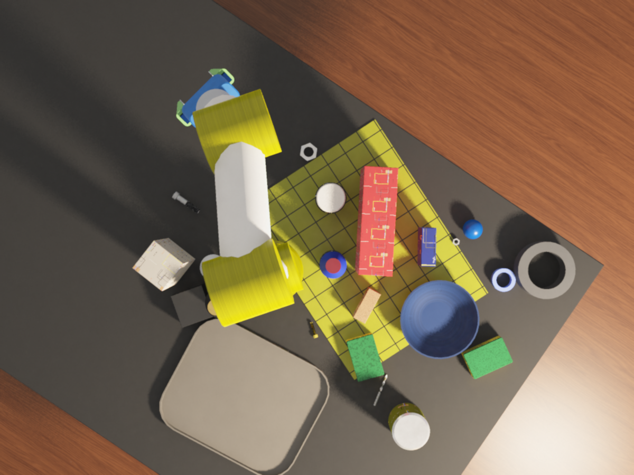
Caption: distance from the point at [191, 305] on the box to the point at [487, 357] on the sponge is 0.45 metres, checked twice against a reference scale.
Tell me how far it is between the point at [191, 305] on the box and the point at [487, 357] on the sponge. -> 0.45 metres.
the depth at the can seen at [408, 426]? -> Around 1.48 metres.
